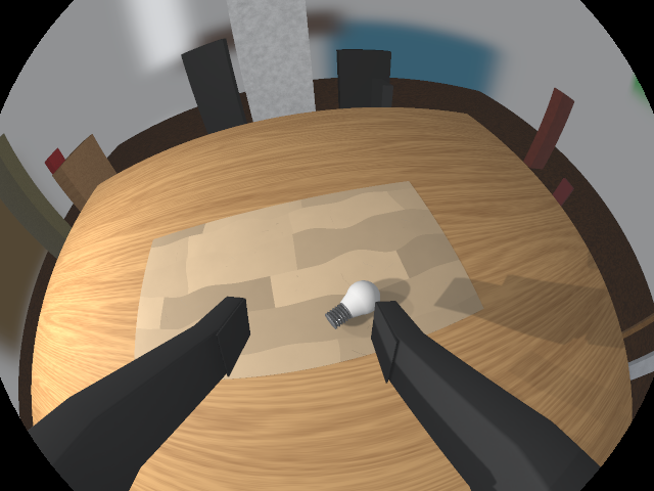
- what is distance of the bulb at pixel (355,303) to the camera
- That's 17.2 centimetres.
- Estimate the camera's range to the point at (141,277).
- The depth is 22.5 centimetres.
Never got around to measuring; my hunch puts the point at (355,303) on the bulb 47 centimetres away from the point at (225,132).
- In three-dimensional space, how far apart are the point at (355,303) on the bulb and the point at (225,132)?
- That's roughly 49.9 centimetres.
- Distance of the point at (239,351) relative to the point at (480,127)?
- I get 68 centimetres.
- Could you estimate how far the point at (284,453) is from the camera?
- 12.1 centimetres from the camera.
